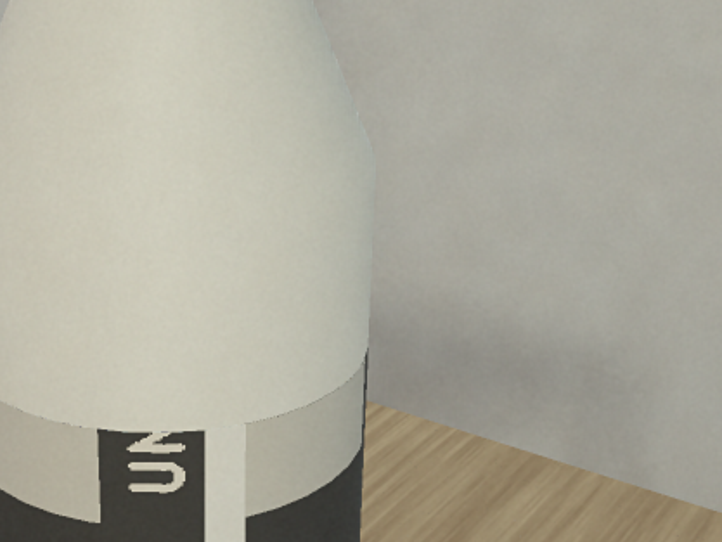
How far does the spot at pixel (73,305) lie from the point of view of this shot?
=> 20.7 cm
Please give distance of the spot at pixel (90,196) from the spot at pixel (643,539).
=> 31.7 cm
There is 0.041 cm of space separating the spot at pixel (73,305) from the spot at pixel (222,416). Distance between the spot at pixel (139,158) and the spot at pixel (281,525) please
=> 7.1 cm
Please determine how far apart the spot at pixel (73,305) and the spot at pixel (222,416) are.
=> Roughly 3.1 cm. The 0.041 cm figure must have the wrong number or unit.
